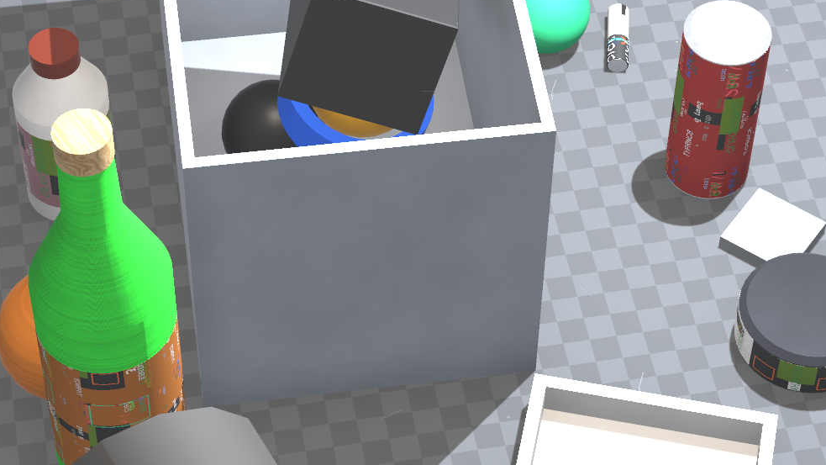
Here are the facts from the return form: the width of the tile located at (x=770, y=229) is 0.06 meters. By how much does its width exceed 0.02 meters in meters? 0.04 meters.
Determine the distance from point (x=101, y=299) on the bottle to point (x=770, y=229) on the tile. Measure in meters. 0.57 meters.
